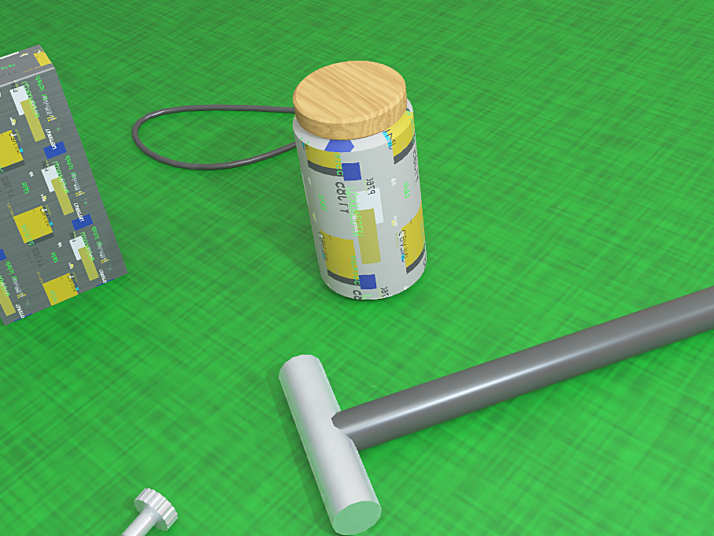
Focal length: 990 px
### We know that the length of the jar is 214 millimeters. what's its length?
214 millimeters

